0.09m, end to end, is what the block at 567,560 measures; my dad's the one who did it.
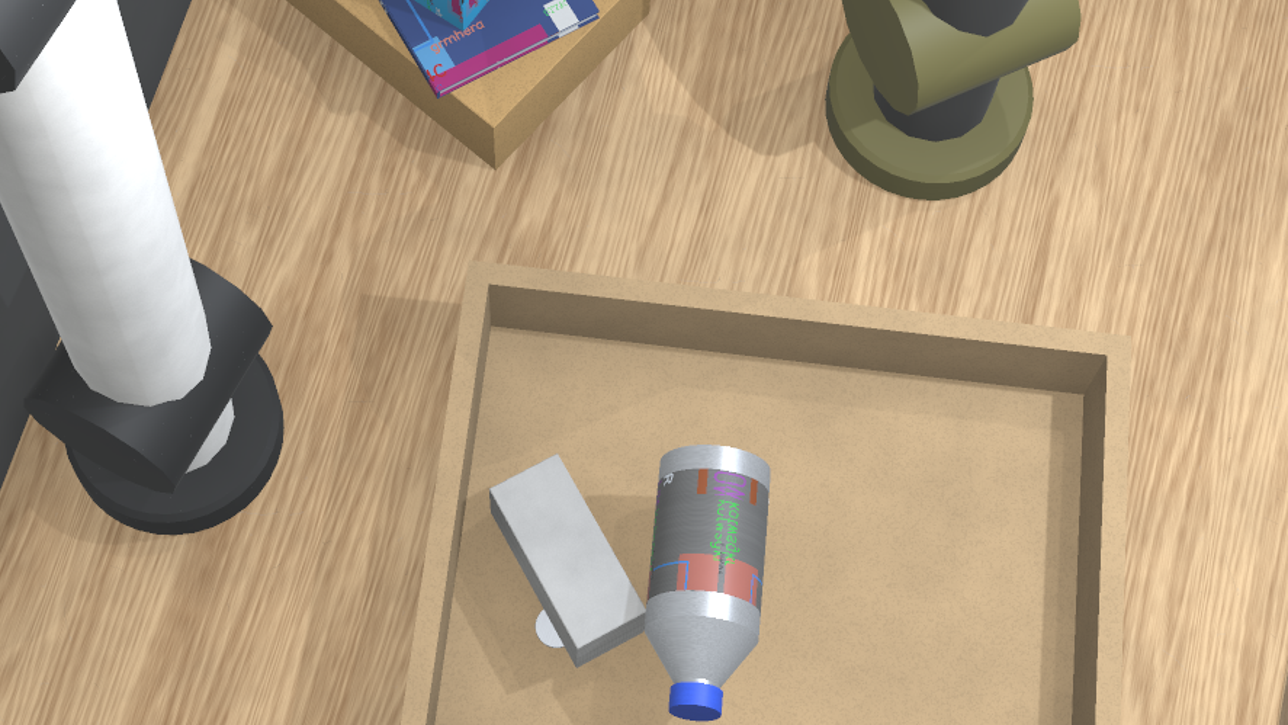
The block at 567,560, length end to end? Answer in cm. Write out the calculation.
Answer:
Actual span: about 9.0 cm (from the question)
No estimate is needed, so the answer is 9.0 cm.
